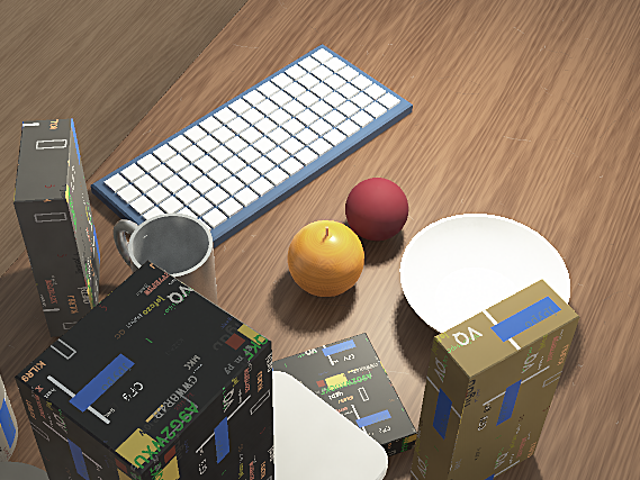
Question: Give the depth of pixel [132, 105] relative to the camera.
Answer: 220.7 cm

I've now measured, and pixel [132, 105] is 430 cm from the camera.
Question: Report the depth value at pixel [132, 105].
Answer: 430 cm

